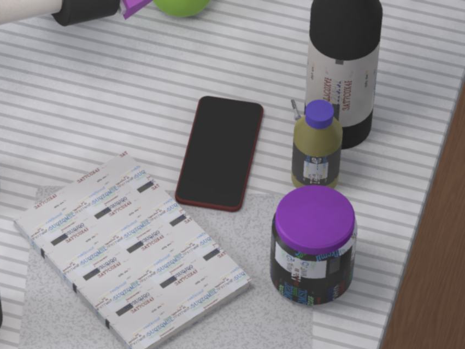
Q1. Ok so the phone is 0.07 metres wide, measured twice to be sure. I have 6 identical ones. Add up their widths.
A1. 0.42 metres

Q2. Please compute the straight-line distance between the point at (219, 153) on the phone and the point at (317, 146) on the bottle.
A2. approx. 0.13 metres

